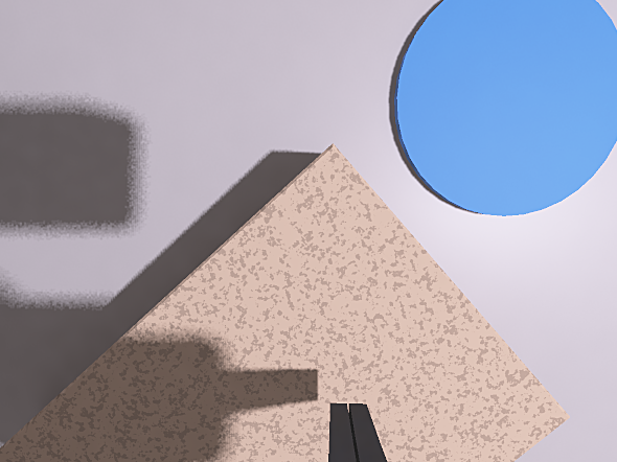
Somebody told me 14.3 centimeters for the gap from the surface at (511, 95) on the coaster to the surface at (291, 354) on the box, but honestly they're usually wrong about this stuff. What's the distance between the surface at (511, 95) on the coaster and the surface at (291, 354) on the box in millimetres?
Looks like 125 millimeters.
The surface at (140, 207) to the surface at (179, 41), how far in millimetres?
About 65 millimeters, straight-line.
